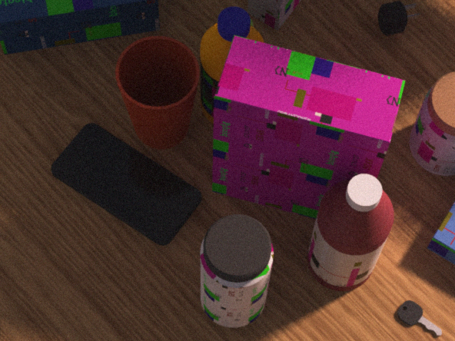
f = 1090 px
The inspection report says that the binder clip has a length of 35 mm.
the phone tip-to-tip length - 144 mm
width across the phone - 71 mm
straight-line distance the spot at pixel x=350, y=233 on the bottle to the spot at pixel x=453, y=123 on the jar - 170 mm
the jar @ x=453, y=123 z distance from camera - 1049 mm
